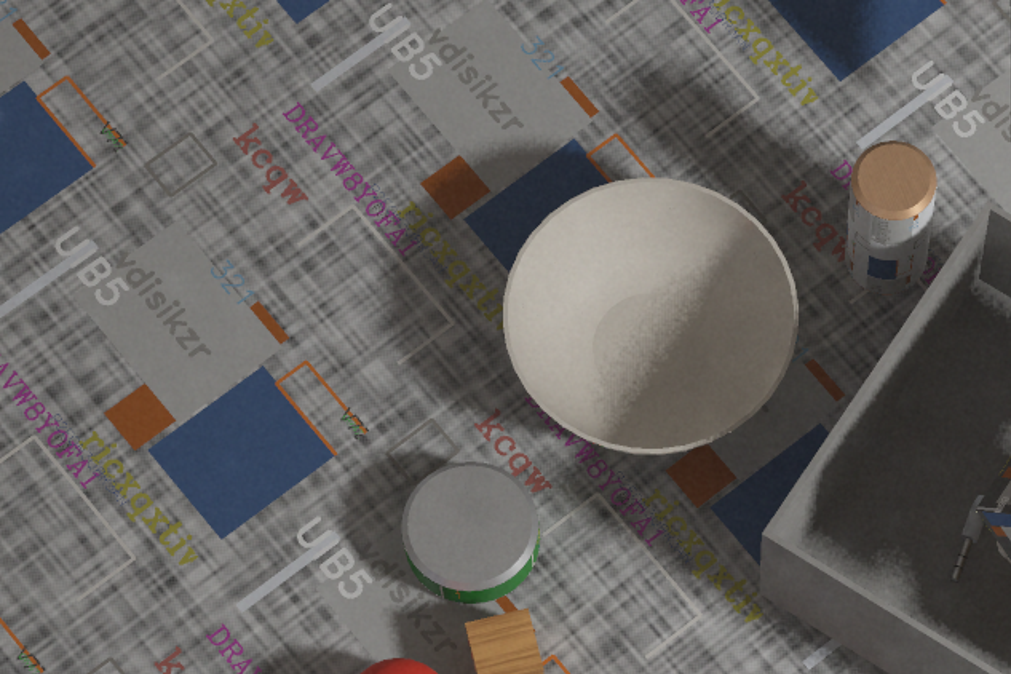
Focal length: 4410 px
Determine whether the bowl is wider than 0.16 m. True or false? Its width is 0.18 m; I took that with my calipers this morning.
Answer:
true
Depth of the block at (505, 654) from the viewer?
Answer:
It's 2.72 m away.
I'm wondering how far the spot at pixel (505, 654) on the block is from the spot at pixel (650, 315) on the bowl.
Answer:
0.26 m
